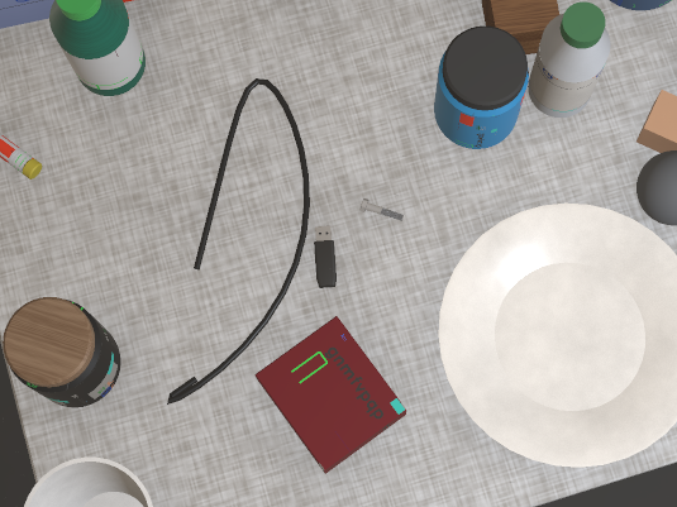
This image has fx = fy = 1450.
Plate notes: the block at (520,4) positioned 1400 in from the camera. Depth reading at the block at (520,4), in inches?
1400 in can't be right. It looks like about 43.5 in.
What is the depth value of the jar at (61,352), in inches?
Estimated at 39 in.
